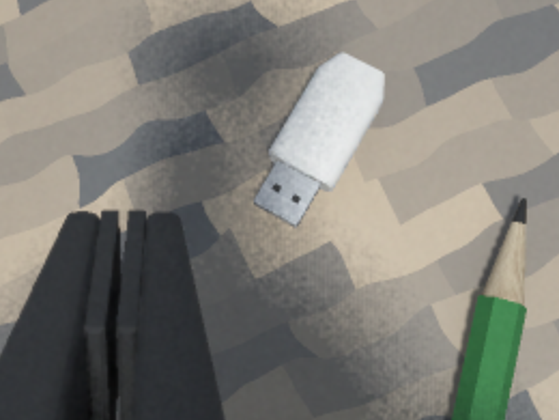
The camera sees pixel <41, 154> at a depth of 8.8 inches.
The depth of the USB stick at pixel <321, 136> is 8.4 inches.
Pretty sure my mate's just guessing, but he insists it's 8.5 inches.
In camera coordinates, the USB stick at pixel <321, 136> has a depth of 8.4 inches.
